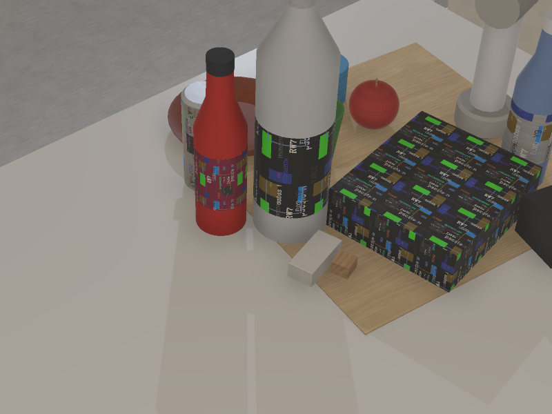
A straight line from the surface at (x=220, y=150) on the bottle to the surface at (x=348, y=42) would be 467 millimeters long.
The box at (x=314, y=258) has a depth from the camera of 1156 millimeters.
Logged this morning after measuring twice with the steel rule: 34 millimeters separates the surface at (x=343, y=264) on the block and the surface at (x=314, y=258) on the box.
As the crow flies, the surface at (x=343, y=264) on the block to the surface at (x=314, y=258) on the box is 34 millimeters.
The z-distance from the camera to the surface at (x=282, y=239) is 1205 millimeters.
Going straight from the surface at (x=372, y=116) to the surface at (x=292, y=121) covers 270 millimeters.
